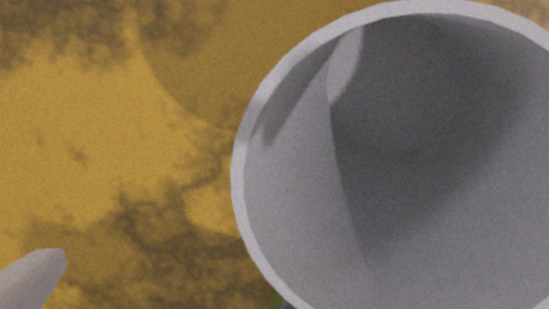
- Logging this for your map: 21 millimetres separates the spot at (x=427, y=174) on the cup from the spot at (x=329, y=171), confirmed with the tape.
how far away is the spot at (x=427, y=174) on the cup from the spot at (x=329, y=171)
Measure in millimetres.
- 21 millimetres
